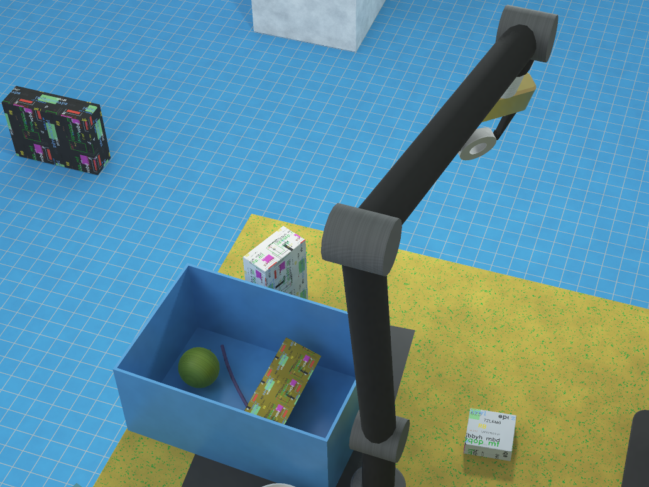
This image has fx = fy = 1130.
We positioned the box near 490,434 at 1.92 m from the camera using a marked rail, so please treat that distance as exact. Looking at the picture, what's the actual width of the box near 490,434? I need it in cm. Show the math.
Distance: about 192.0 cm (your figure)
Edges: (467, 430), (513, 438)
Size in pixels = sqrt((513 - 467)^2 + (438 - 430)^2) = 47 px
Physical size = distance * size in pixels / focal length = 192.0 * 47 / 1130 = 8.0 cm
